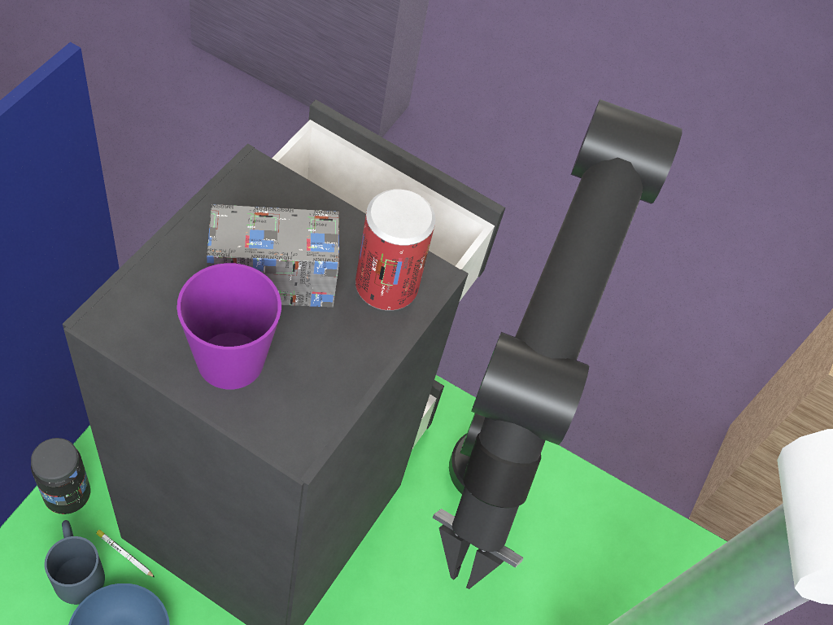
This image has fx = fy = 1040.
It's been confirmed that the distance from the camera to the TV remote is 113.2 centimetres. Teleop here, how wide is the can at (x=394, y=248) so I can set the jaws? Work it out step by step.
Depth ≈ 99.6 cm
Edges: (361, 241), (426, 258)
Size in the image = √((426 − 361)² + (258 − 241)²) = 67 px
Physical size = depth × size in the image / focal length = 99.6 × 67 / 1040 = 6.4 cm
